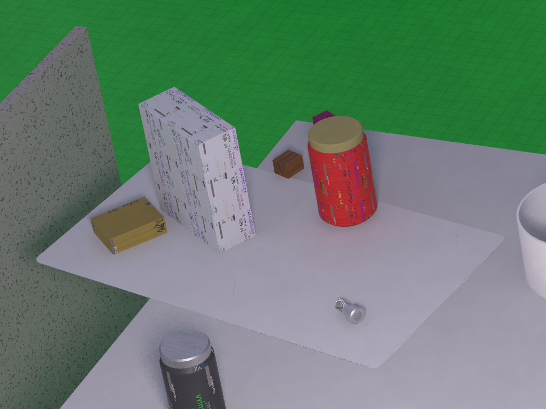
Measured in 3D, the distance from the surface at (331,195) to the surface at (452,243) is 18cm.
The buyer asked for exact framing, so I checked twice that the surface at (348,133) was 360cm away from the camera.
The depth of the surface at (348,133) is 360cm.
